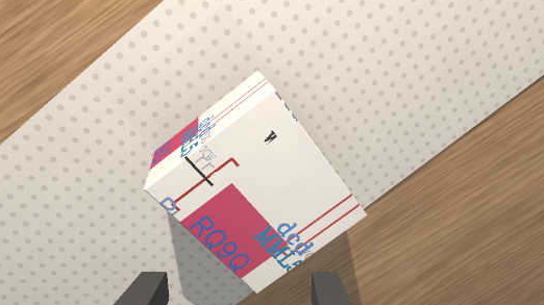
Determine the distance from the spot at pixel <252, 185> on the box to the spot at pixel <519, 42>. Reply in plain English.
Taking depth into account, the spot at pixel <252, 185> on the box and the spot at pixel <519, 42> are 222 millimetres apart.
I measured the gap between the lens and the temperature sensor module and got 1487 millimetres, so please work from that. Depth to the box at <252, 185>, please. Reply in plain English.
The z-distance from the camera to the box at <252, 185> is 207 millimetres.
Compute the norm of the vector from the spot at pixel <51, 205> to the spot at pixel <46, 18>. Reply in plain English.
In the real scene, the spot at pixel <51, 205> and the spot at pixel <46, 18> are separated by 120 millimetres, point to point.
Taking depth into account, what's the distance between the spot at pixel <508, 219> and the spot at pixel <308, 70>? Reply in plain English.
From the spot at pixel <508, 219> to the spot at pixel <308, 70> it is 238 millimetres.
